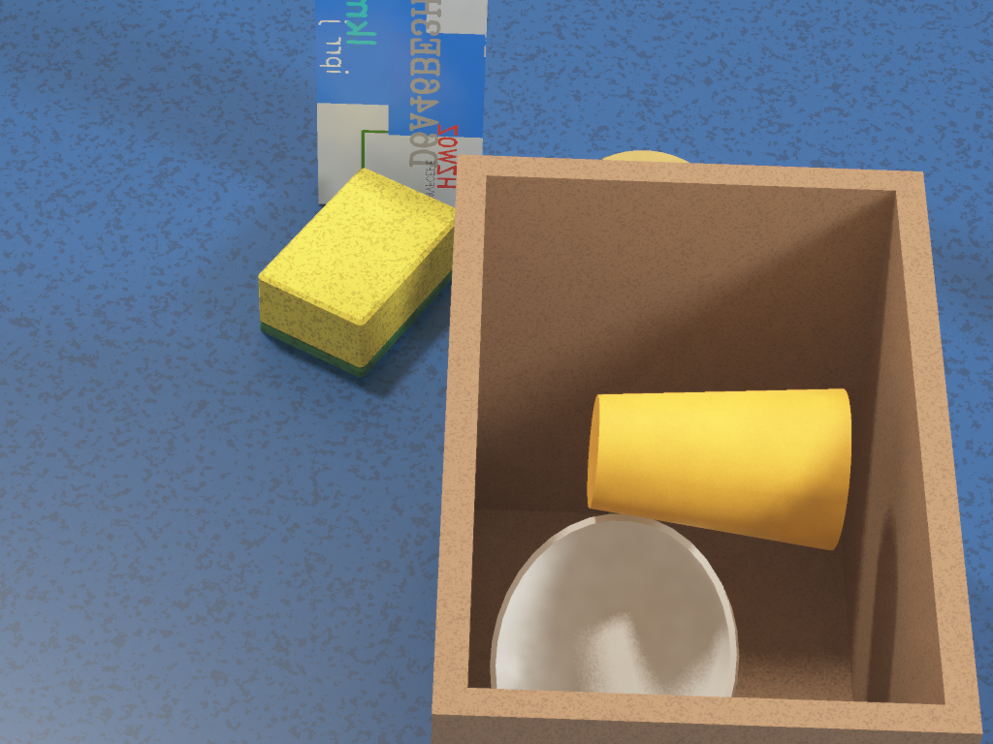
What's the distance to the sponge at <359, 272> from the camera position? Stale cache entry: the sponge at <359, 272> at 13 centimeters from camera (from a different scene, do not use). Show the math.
Physical size ≈ 10.4 cm
Edge pixels: (292, 346), (428, 195)
Apparent size = sqrt((428 - 292)^2 + (346 - 195)^2) = 203 px
Focal length ≈ 3100 px
Depth = focal length * physical size / apparent size = 3100 * 10.4 / 203 = 158.8 cm
